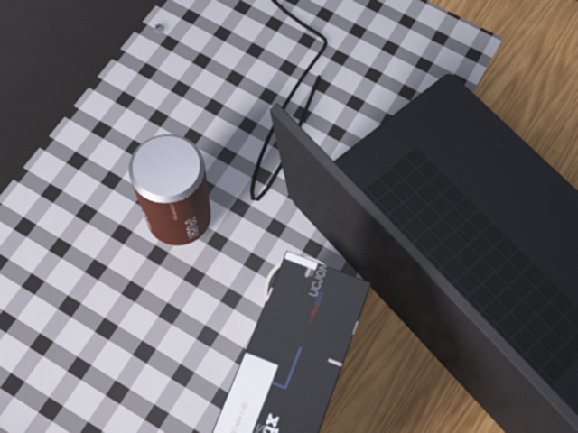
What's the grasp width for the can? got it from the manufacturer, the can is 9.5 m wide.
About 0.06 m, going by the photo. Is 9.5 m a typo?
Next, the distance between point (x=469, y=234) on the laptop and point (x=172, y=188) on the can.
0.31 m
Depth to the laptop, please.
0.72 m
